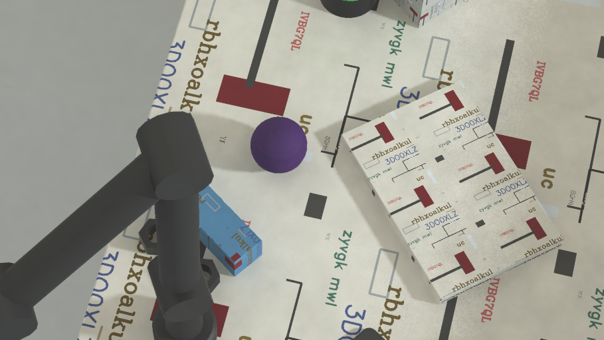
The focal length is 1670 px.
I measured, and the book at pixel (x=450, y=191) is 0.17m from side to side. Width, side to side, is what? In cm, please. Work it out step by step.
Real size ~ 17.0 cm (from the question)
Answer: 17.0 cm
